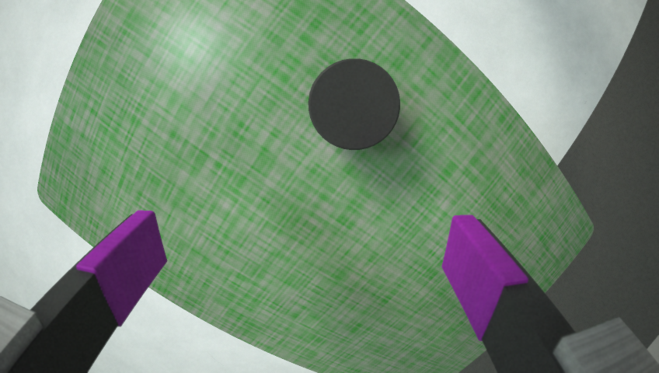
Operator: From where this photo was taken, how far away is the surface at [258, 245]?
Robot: roughly 218 millimeters
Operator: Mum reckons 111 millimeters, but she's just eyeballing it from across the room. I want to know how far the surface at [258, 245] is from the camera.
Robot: roughly 218 millimeters
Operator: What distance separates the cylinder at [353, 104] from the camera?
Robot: roughly 145 millimeters
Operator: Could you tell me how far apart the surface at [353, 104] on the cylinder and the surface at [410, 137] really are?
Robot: roughly 68 millimeters
